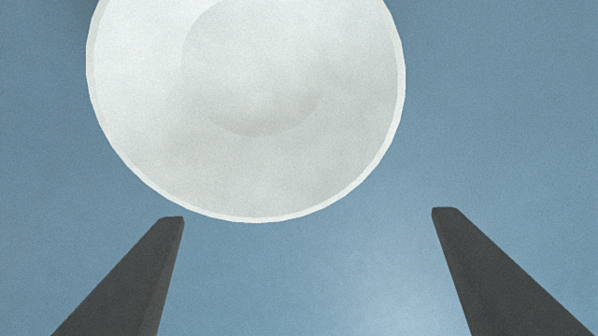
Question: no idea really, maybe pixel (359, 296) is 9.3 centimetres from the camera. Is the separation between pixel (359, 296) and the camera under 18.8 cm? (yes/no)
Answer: no

